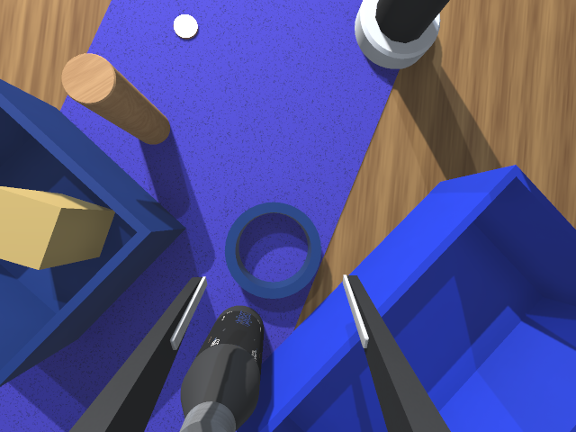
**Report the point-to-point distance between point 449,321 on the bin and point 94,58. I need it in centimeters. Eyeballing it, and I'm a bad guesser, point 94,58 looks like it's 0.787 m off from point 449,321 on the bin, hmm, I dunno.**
40.7

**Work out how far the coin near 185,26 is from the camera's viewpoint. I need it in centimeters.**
25.3

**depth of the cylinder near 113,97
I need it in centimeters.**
16.7

